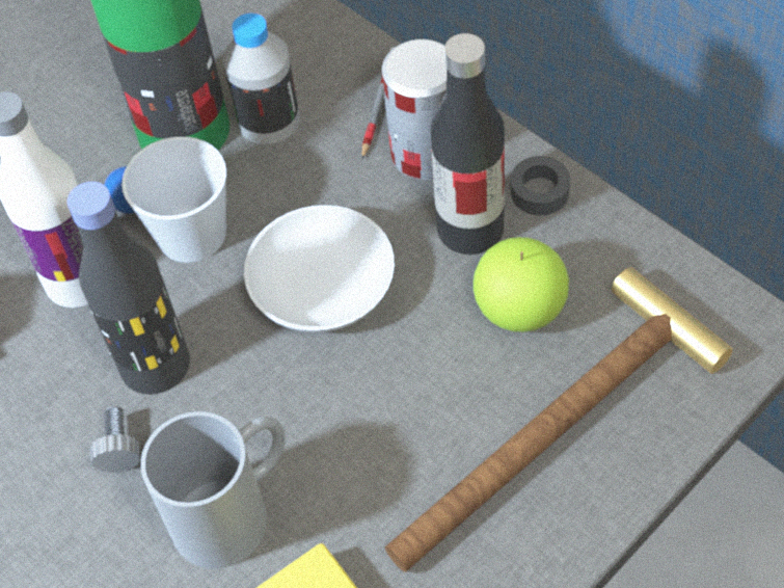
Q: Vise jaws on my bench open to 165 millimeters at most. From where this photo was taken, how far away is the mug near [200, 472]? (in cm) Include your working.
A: True size ≈ 8.3 cm
Endpoints: (146, 486), (259, 494)
Size in pixels = √((259 − 146)² + (494 − 486)²) = 113 px
Focal length ≈ 1400 px
Distance from the camera = focal length × true size / size in pixels = 1400 × 8.3 / 113 = 102.8 cm
